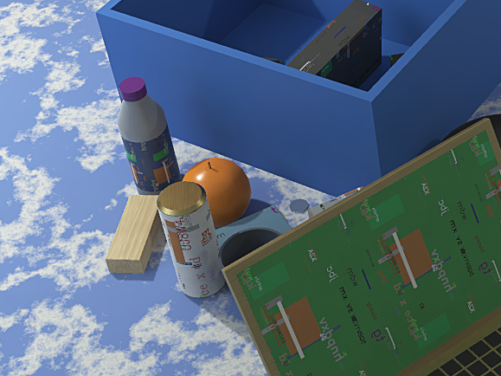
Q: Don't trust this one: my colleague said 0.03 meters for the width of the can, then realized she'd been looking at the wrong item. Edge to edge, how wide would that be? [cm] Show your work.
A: Depth ≈ 145.3 cm
Edges: (168, 245), (215, 233)
Apparent size = √((215 - 168)² + (245 - 233)²) = 49 px
Focal length ≈ 1360 px
Physical size = depth · apparent size / focal length = 145.3 · 49 / 1360 = 5.2 cm
